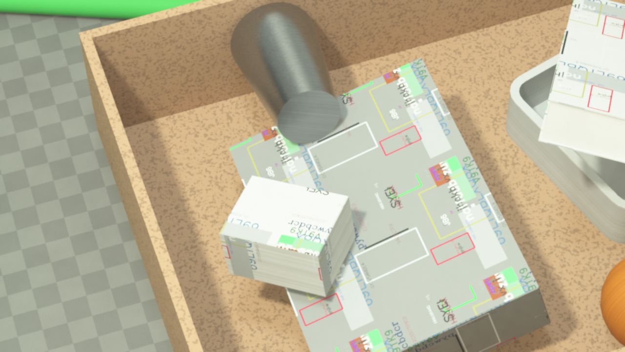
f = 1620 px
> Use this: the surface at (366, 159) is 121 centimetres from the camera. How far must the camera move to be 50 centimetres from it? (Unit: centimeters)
It works out to 71 centimetres.
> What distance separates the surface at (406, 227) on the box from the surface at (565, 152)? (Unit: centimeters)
It comes to 16 centimetres.
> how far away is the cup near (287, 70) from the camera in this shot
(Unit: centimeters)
The depth is 122 centimetres.
